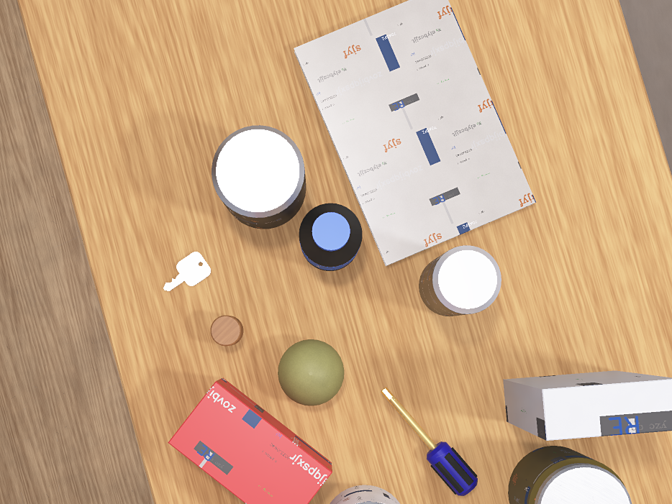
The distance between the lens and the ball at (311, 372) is 97 centimetres.
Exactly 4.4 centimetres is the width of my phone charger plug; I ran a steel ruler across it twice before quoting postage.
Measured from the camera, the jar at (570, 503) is 89.8 centimetres away.
